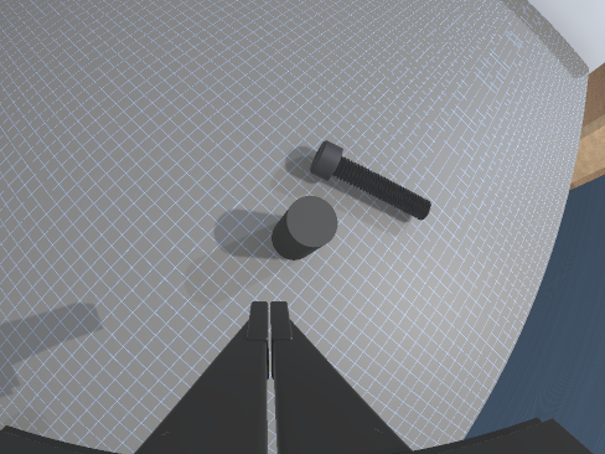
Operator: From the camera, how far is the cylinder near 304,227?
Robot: 237 millimetres
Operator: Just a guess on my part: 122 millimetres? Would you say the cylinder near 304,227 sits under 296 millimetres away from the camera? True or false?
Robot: true
